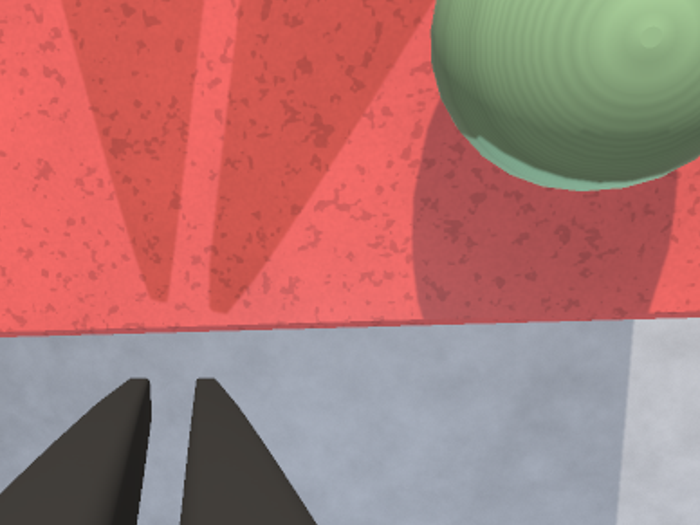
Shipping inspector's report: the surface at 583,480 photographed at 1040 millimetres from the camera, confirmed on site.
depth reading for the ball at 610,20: 92 millimetres
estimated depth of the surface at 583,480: 1040 millimetres
